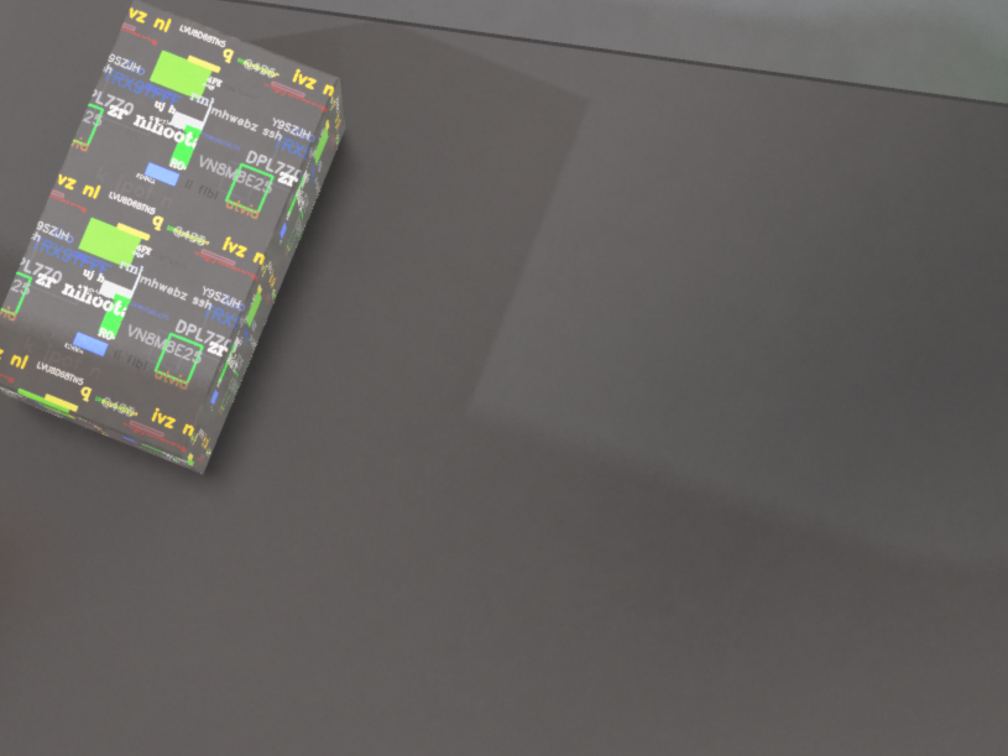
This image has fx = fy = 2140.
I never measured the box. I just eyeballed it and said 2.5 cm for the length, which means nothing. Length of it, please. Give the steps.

Distance ~ 66.5 cm
Opposite edges: (86, 427), (245, 41)
Span in pixels = sqrt((245 - 86)**2 + (427 - 41)**2) = 417 px
True span = distance * span in pixels / focal length = 66.5 * 417 / 2140 = 13.0 cm
